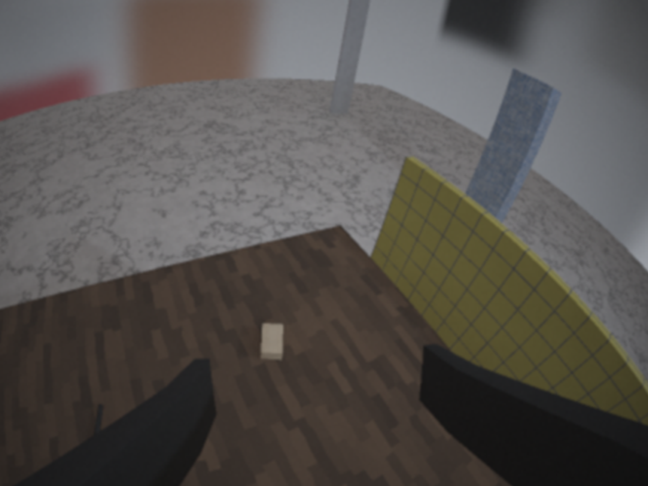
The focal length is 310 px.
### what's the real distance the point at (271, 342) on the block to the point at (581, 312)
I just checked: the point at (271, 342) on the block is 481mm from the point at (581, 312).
Straight line: 481mm.

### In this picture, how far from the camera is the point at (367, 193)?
2295mm.

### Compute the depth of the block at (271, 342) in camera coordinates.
Depth: 391mm.

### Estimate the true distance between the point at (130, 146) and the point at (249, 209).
Straight line: 1464mm.

